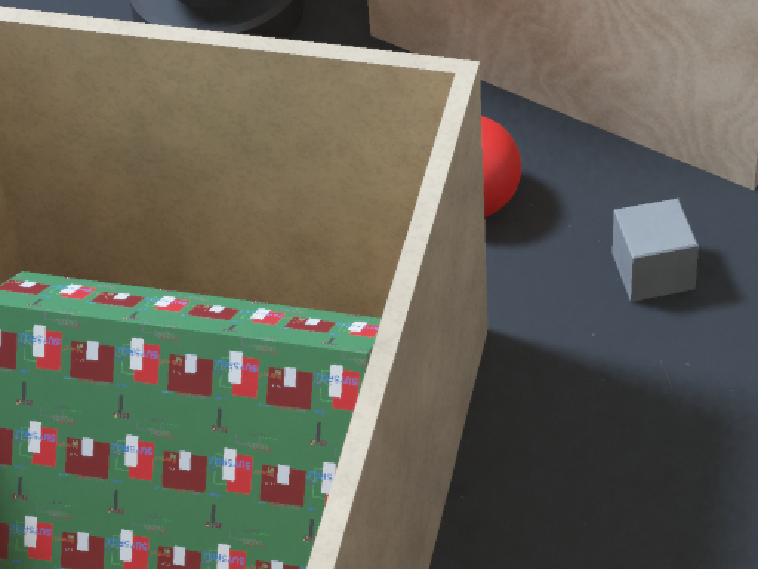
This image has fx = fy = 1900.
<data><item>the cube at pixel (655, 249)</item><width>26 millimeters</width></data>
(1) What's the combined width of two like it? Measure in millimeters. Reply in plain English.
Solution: That comes to 52 millimetres.
